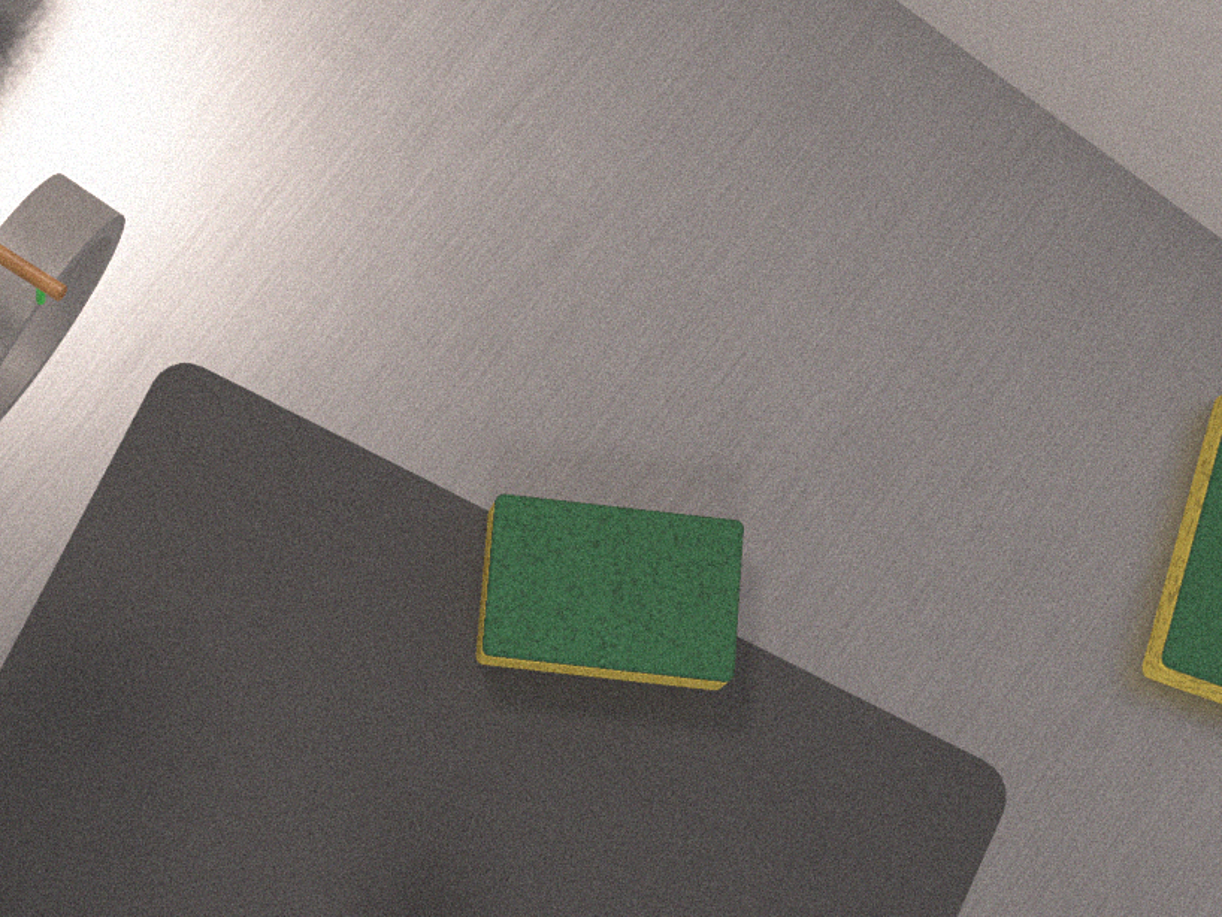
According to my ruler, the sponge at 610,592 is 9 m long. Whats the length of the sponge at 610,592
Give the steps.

9 m can't be right, so I'll go by the picture.
Distance from the camera ~ 128.6 cm
Endpoints: (482, 577), (738, 606)
Span in pixels = sqrt((738 - 482)**2 + (606 - 577)**2) = 258 px
Focal length ~ 3530 px
Real span = distance from the camera * span in pixels / focal length = 128.6 * 258 / 3530 = 9.4 cm
